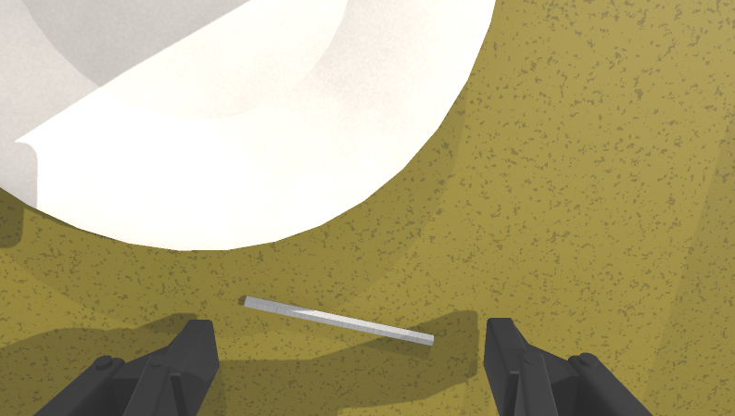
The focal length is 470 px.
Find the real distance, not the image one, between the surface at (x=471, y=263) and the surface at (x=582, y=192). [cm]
4 centimetres
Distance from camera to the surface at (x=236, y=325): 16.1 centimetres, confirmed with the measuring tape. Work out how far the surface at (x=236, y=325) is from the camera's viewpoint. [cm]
16.1 centimetres
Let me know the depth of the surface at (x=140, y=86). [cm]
13.1 centimetres
